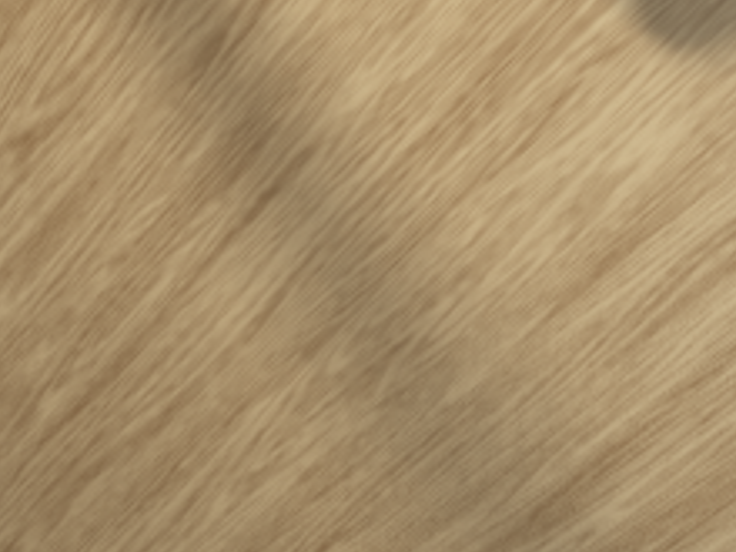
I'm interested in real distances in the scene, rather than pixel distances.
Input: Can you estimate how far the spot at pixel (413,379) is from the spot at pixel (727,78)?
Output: approx. 9.6in
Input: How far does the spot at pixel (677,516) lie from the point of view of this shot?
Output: approx. 24.8in
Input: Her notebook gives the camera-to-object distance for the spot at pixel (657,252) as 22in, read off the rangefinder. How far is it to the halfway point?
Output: 11in
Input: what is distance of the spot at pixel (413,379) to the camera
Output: approx. 25.3in
